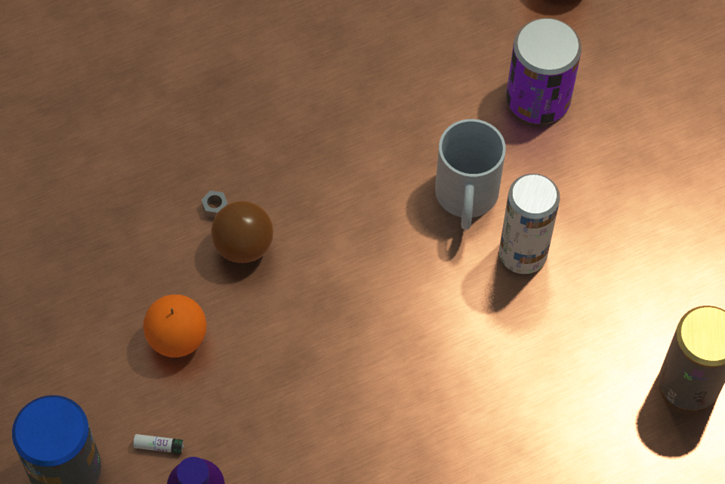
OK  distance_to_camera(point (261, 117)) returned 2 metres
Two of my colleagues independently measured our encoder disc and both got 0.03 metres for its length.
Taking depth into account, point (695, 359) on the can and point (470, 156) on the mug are 0.37 metres apart.
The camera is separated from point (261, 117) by 2 metres.
